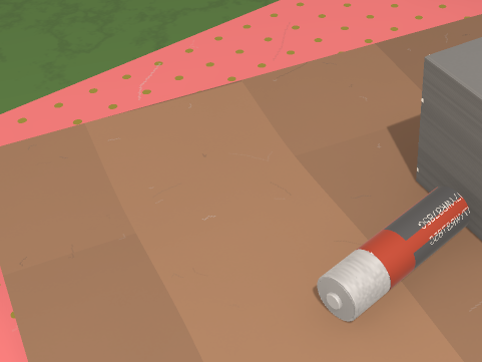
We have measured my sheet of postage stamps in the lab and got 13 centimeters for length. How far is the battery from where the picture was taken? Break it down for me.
True span ≈ 1.4 cm
Endpoints: (378, 231), (410, 272)
Apparent span = √((410 - 378)² + (272 - 231)²) = 52 px
Focal length ≈ 830 px
Depth = focal length · true span / apparent span = 830 · 1.4 / 52 = 22.3 cm
